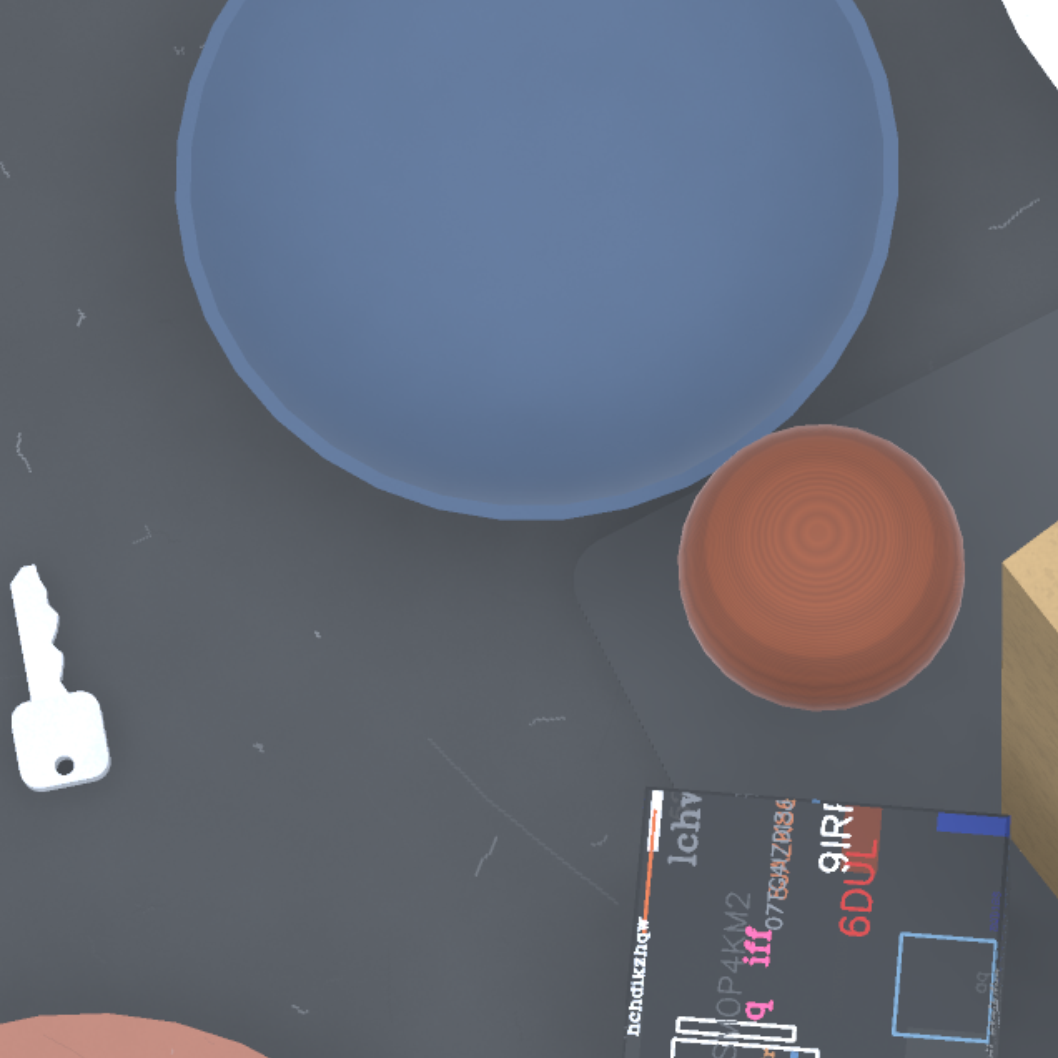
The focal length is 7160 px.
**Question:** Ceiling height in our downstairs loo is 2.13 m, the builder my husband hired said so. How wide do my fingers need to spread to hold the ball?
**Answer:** About 0.06 m across.

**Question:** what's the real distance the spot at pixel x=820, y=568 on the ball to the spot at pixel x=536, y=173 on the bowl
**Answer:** Somewhere around 0.13 m.

